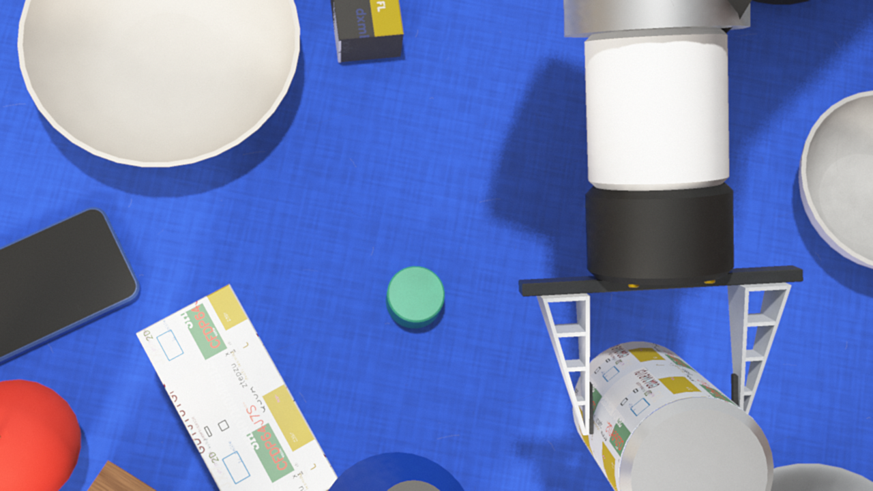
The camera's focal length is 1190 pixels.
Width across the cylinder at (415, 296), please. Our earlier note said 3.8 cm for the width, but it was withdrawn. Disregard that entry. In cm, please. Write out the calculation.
Depth ~ 75.7 cm
Endpoints: (388, 288), (441, 306)
Size in the image = sqrt((441 - 388)**2 + (306 - 288)**2) = 56 px
Real size = depth * size in the image / focal length = 75.7 * 56 / 1190 = 3.6 cm
